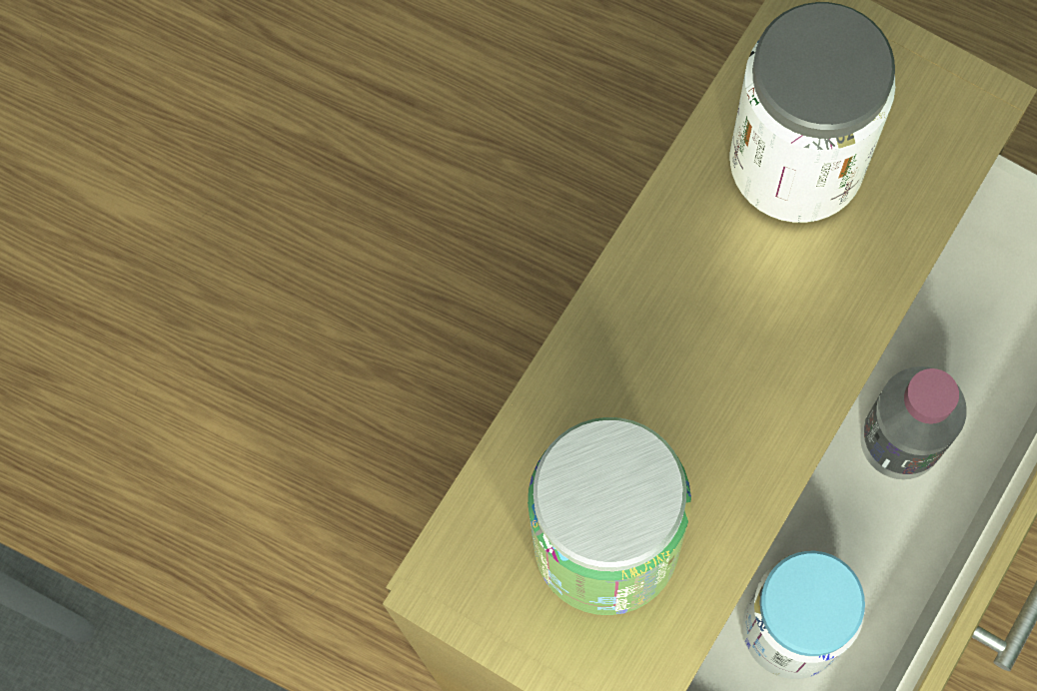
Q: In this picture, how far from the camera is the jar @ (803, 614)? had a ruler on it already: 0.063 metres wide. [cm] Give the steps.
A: Real span = 6.3 cm (your figure)
Edges: (764, 575), (841, 653)
Span in the image = √((841 − 764)² + (653 − 575)²) = 110 px
Focal length ≈ 1750 px
Depth = focal length × real span ÷ span in the image = 1750 × 6.3 ÷ 110 = 100.2 cm
